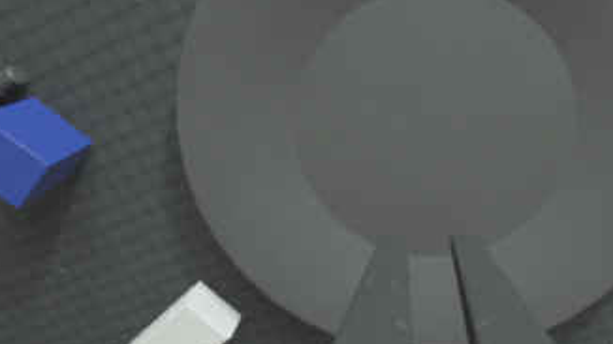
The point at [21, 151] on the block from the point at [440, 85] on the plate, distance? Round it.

19 centimeters

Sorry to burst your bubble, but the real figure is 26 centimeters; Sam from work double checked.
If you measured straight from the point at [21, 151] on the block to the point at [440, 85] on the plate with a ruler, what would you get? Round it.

26 centimeters

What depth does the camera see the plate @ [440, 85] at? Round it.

33 centimeters

